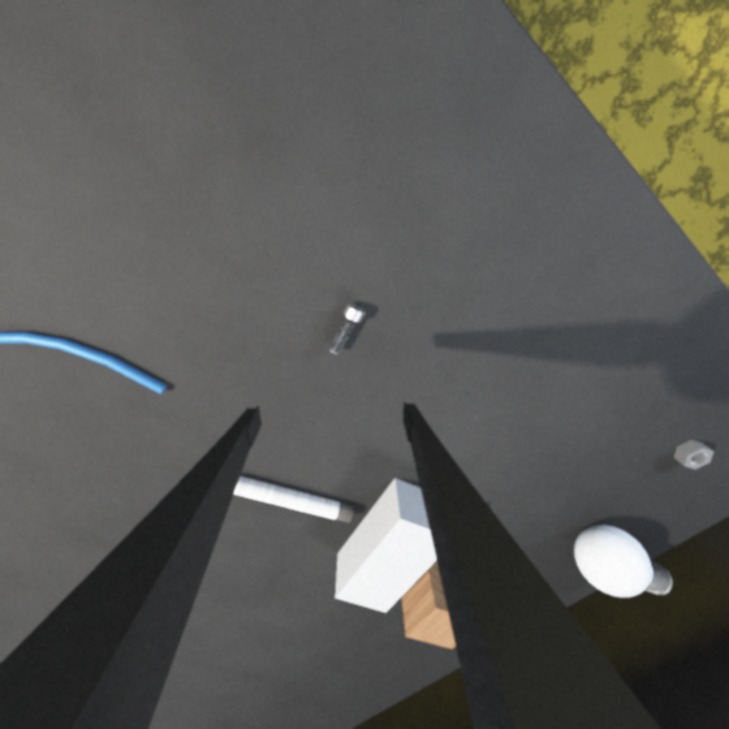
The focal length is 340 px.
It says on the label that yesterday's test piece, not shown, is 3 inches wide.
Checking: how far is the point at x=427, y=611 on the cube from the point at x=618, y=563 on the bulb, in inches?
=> 6.2 inches
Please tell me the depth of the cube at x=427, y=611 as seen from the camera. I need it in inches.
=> 11.2 inches
